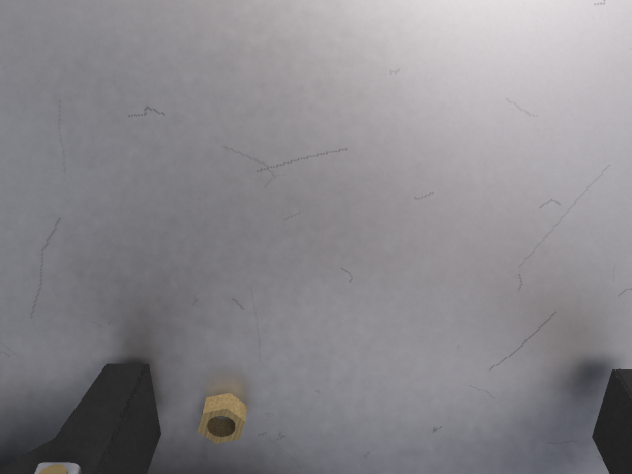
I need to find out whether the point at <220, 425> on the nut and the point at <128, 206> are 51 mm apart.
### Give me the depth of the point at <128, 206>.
111 mm

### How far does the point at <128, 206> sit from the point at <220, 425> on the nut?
56 mm

